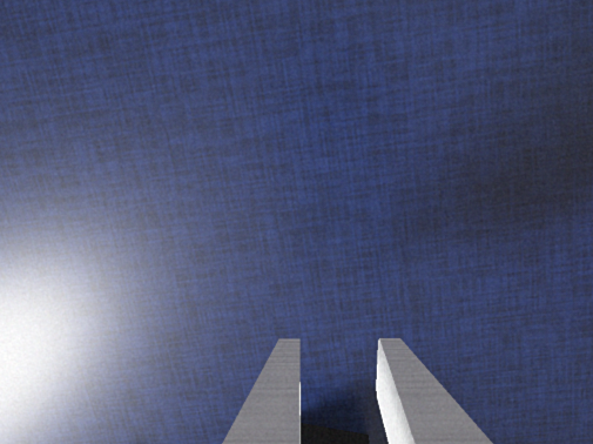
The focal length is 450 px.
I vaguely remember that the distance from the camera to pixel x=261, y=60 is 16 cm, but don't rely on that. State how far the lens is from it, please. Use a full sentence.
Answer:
Pixel x=261, y=60 is at a depth of 14 cm.
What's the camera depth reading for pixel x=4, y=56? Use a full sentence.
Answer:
The distance from the camera to pixel x=4, y=56 is 14.4 cm.
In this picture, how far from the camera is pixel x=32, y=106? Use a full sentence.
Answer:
Pixel x=32, y=106 is at a depth of 14.8 cm.
